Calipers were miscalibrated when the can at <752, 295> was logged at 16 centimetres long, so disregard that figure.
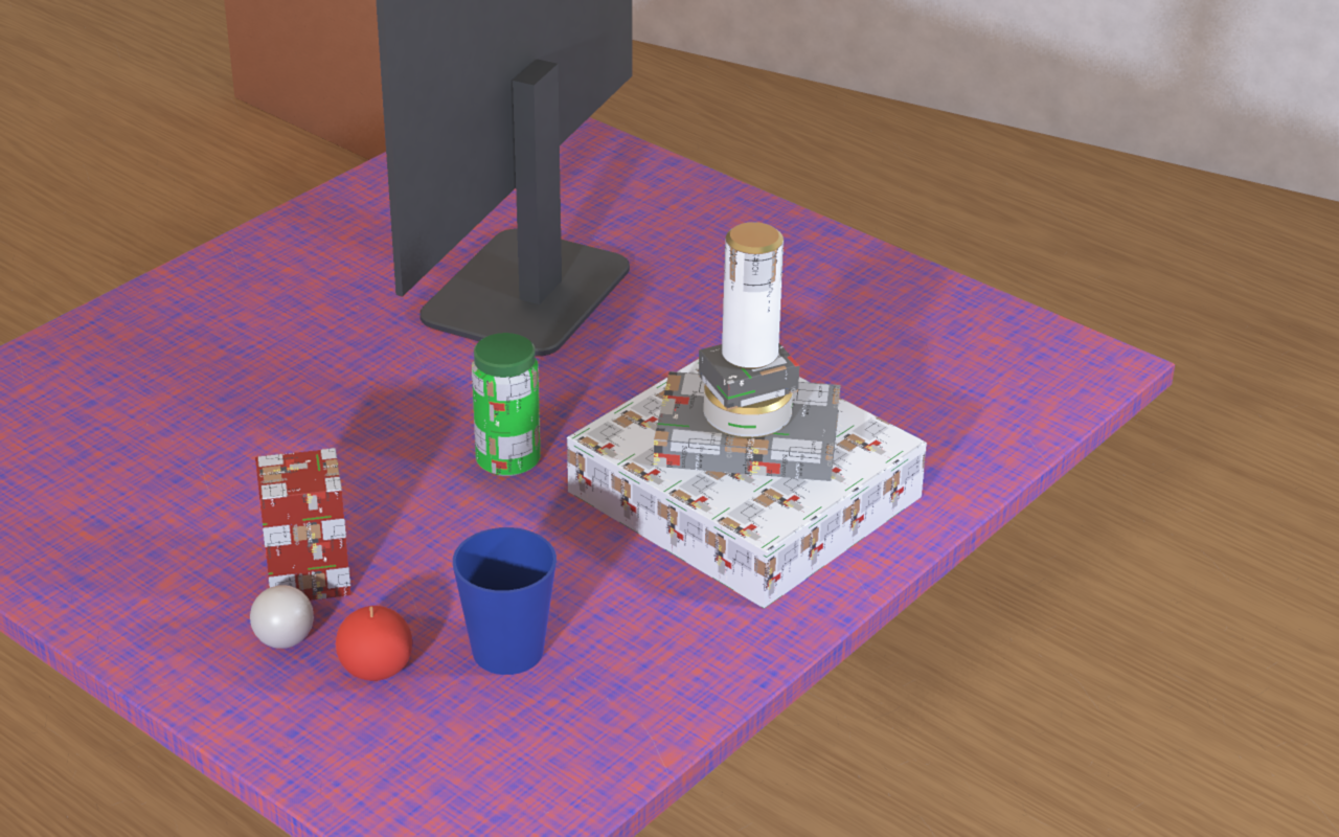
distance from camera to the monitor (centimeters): 238
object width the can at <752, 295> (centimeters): 5
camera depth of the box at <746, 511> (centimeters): 215
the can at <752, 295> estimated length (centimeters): 14
